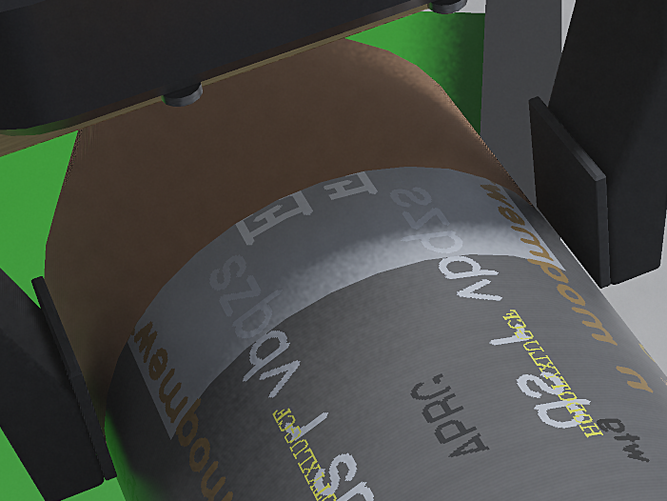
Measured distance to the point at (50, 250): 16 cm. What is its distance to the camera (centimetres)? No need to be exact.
16 cm.
